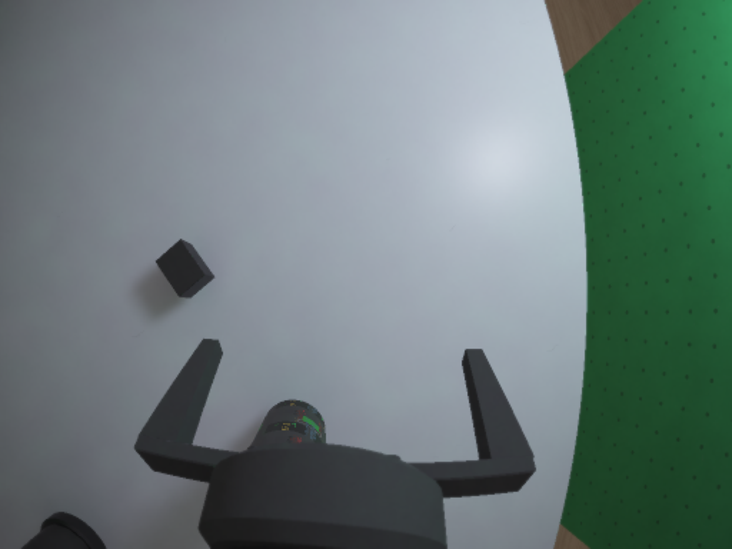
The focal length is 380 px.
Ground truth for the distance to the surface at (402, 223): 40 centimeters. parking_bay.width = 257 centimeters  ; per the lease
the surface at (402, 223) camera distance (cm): 40
